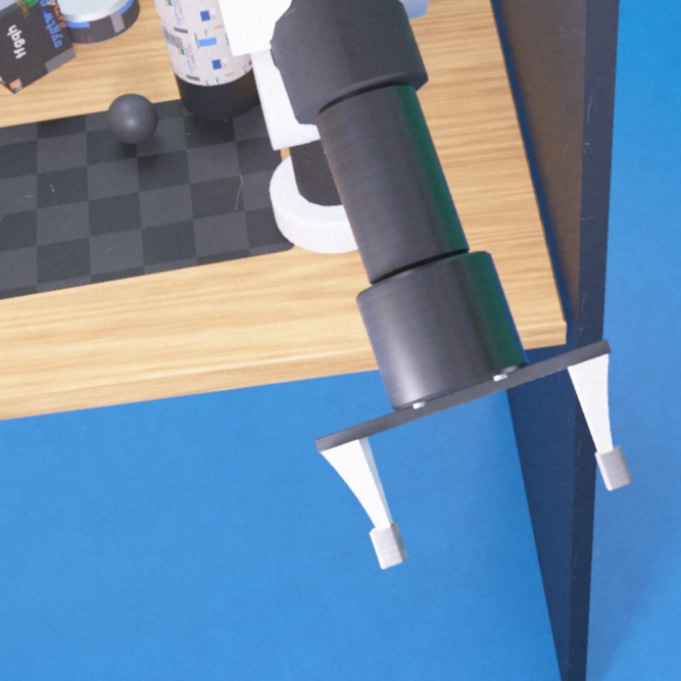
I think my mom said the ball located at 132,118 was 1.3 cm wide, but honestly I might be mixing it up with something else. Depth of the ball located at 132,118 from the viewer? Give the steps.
Real size ≈ 4.2 cm
Endpoints: (114, 100), (150, 136)
Apparent size = √((150 − 114)² + (136 − 100)²) = 51 px
Focal length ≈ 1400 px
Depth = focal length × real size ÷ apparent size = 1400 × 4.2 ÷ 51 = 115.3 cm
